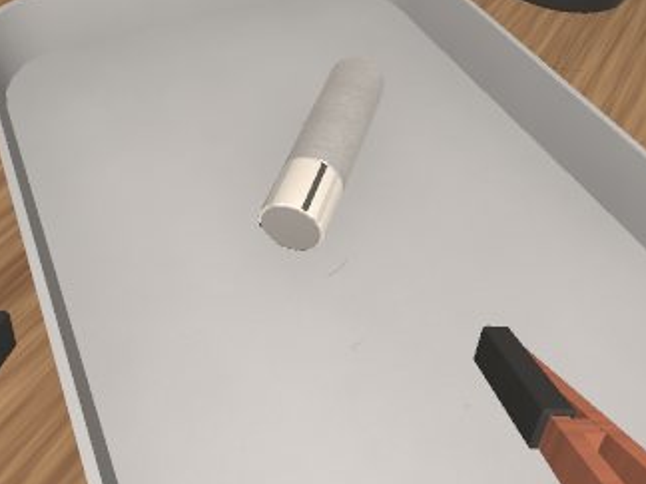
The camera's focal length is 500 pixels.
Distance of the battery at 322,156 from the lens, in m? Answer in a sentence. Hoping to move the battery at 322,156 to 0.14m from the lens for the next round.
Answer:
Its depth is about 0.137m.
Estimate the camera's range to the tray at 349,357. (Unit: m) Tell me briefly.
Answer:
About 0.124m.
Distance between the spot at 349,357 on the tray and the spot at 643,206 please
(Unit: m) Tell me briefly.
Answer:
Estimated: 0.095m.
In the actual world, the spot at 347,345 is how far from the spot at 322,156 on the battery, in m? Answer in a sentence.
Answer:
It comes to 0.05m.
